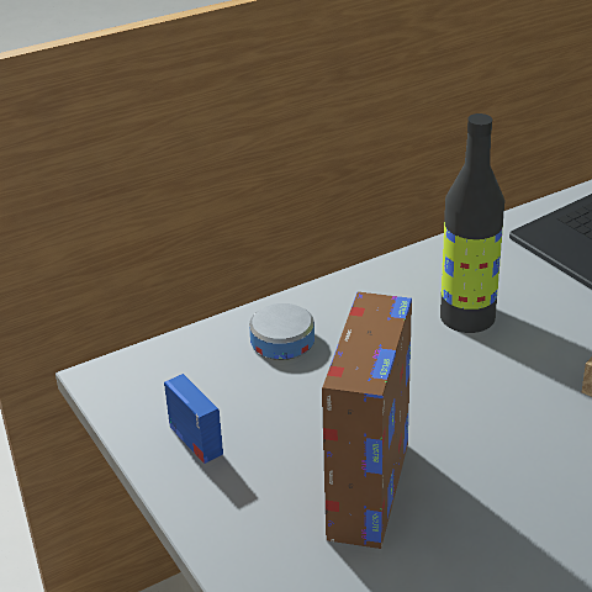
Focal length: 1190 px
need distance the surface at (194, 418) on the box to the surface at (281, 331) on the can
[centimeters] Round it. Around 22cm.
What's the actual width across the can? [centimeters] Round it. Around 8cm.
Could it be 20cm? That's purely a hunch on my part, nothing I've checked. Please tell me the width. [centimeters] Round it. Around 8cm.
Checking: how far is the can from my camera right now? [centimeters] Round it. Around 154cm.
